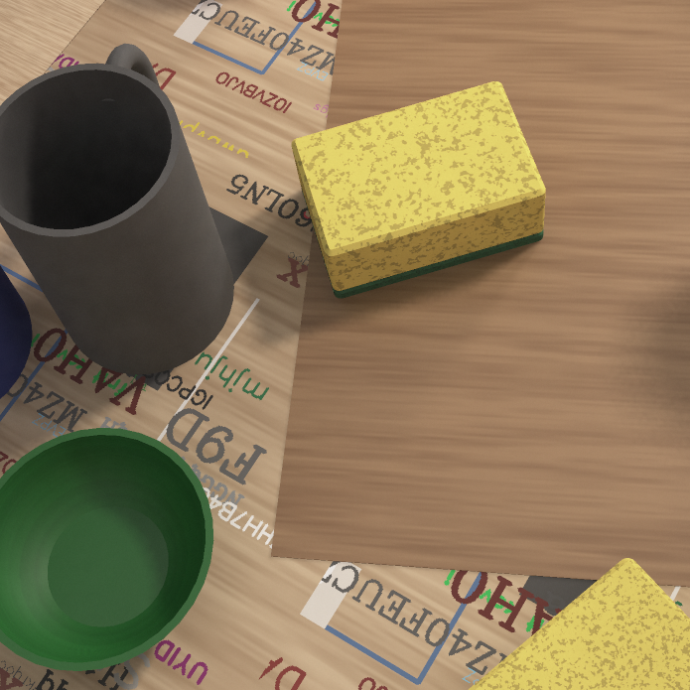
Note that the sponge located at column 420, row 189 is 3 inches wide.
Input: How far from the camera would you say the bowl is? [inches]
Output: 17.4 inches
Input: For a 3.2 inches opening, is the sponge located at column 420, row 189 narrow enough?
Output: yes
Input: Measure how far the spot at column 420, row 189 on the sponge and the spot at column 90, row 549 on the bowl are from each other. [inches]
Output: 6.3 inches
